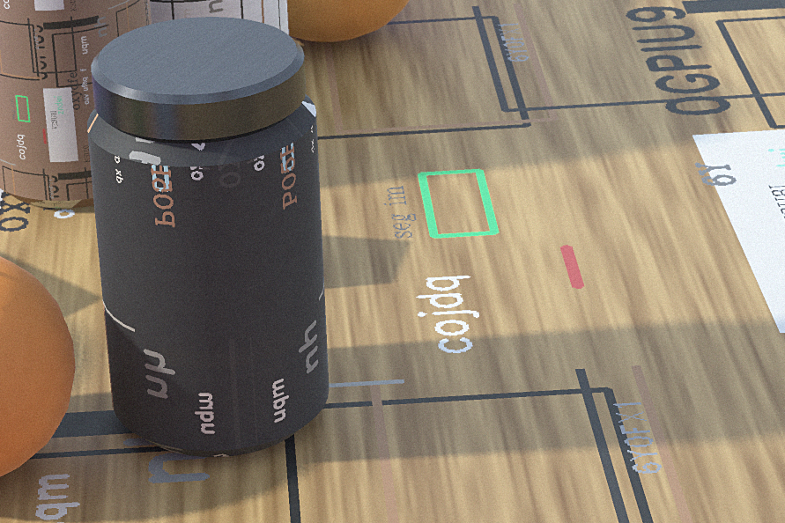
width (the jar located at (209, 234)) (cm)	7
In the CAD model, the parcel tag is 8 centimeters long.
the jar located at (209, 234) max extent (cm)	13
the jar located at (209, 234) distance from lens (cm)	71
